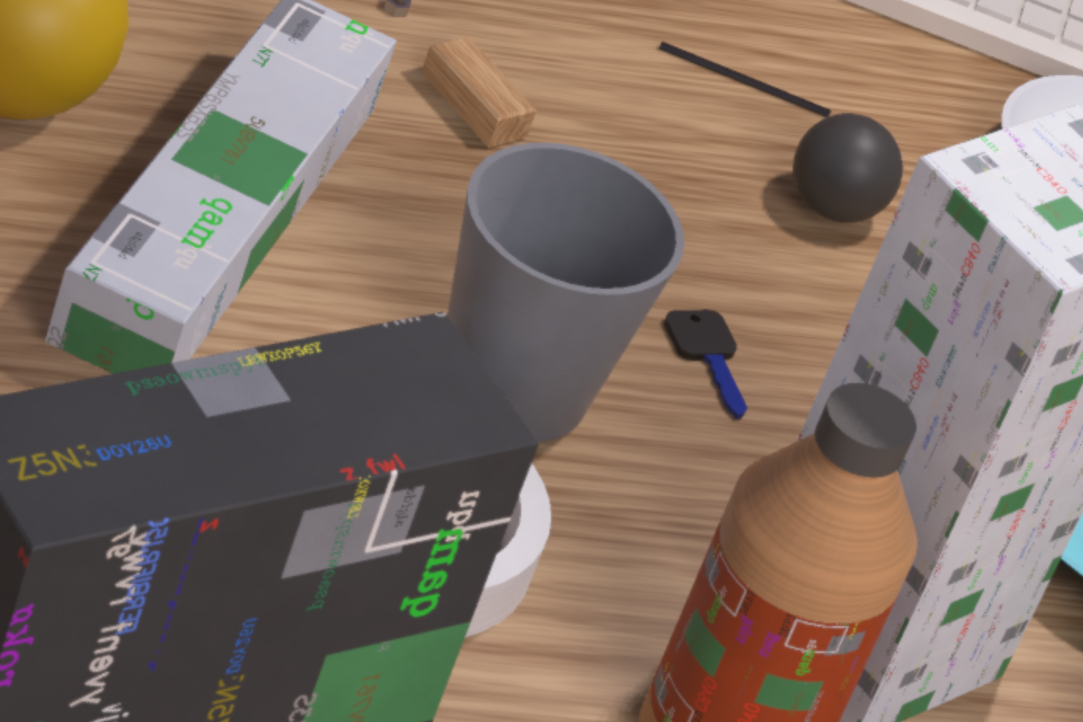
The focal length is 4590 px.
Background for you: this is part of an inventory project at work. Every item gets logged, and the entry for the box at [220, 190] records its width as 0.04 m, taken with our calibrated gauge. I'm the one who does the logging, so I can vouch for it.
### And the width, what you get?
0.04 m

